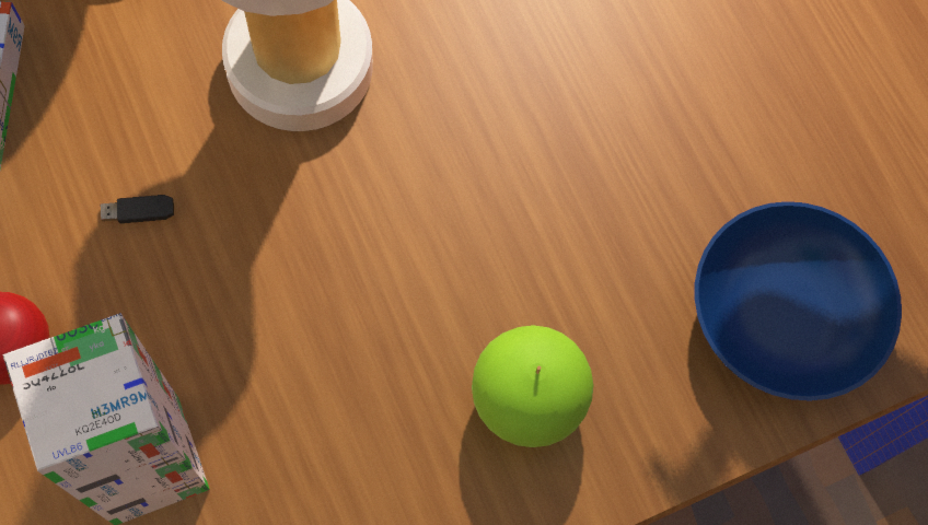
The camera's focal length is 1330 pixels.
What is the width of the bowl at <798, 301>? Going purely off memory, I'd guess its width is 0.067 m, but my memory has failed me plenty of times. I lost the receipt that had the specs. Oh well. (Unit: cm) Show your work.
Distance ≈ 92.1 cm
Edge pixels: (695, 300), (901, 300)
Apparent span = 901 − 695 = 206 px
Physical span = distance × apparent span ÷ focal length = 92.1 × 206 ÷ 1330 = 14.3 cm
